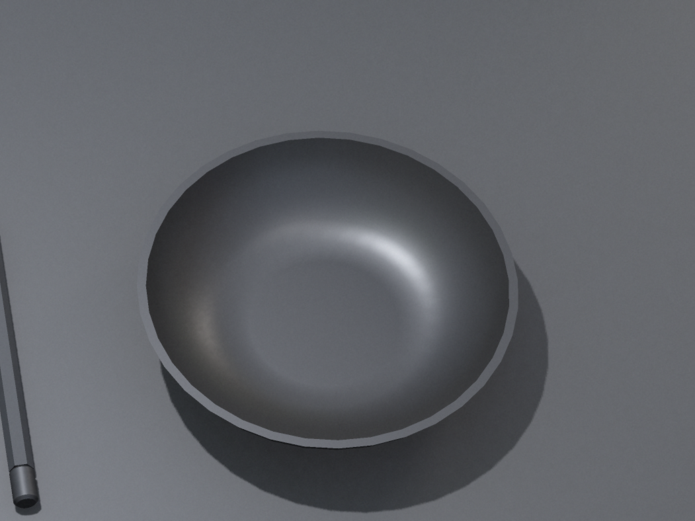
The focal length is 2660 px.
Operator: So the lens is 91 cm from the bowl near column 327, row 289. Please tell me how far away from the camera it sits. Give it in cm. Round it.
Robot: 91
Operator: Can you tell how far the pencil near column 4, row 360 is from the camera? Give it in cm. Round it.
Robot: 88
